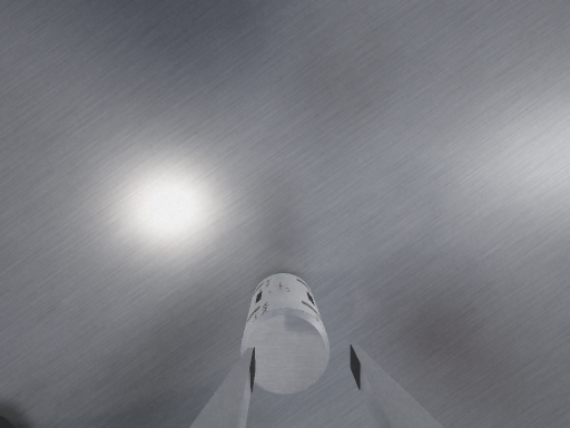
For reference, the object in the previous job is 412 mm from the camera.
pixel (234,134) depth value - 315 mm
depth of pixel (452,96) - 319 mm
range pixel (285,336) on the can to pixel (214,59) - 301 mm
